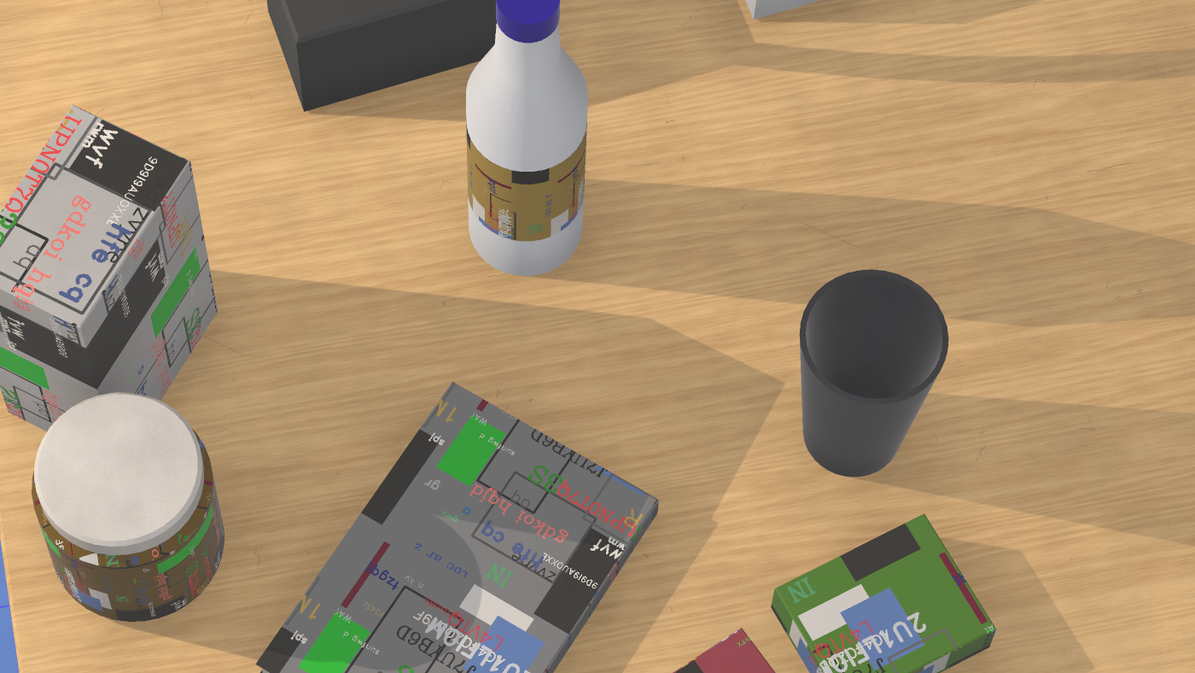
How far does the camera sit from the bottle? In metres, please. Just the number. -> 1.61
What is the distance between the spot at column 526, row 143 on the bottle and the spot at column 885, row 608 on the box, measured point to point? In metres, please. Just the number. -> 0.29
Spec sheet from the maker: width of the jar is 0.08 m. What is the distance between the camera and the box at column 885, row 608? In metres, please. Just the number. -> 1.54
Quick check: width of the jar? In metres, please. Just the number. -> 0.08
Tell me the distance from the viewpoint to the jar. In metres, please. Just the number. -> 1.48
